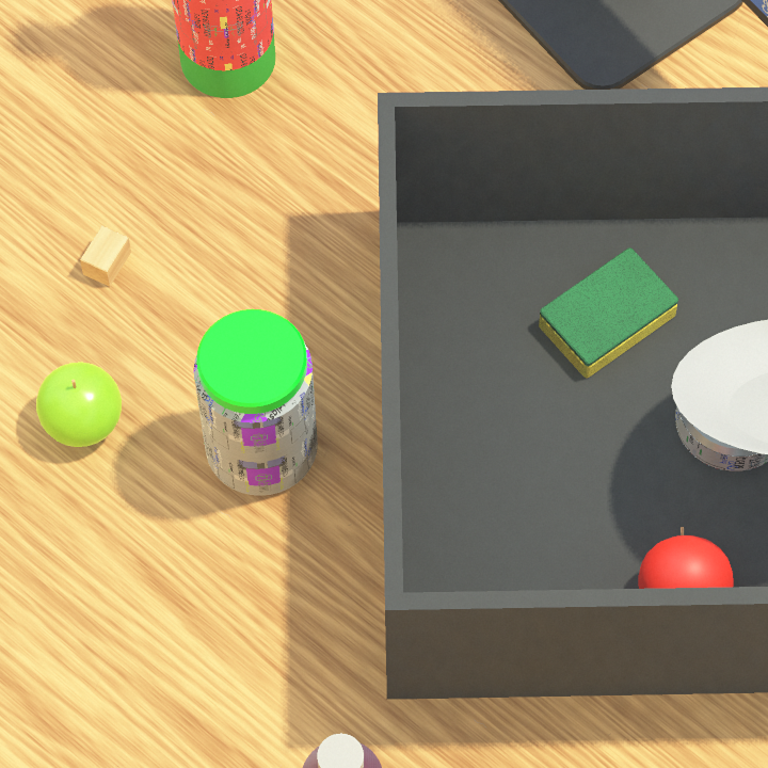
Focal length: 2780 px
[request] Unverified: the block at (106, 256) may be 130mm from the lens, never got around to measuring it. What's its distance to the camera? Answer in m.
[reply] Its depth is about 2.1 meters.
